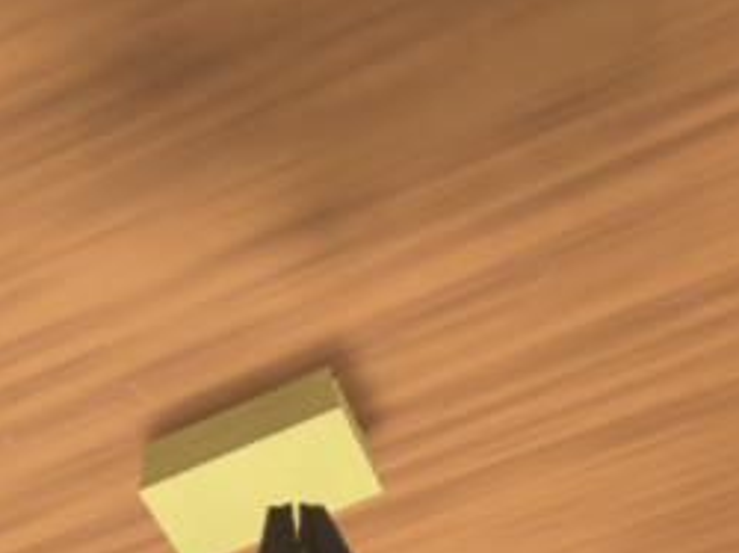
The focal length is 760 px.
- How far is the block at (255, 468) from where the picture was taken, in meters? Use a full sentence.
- The camera sees the block at (255, 468) at a depth of 0.16 metres.
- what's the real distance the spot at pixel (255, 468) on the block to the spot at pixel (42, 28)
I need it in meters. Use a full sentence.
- The Euclidean distance from the spot at pixel (255, 468) on the block to the spot at pixel (42, 28) measures 0.097 metres.
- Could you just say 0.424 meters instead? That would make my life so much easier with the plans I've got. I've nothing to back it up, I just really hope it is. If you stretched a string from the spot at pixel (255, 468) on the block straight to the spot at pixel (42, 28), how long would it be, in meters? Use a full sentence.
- The spot at pixel (255, 468) on the block and the spot at pixel (42, 28) are 0.097 metres apart.
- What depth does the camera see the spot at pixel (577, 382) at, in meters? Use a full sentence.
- The distance between the lens and the spot at pixel (577, 382) is 0.185 metres.
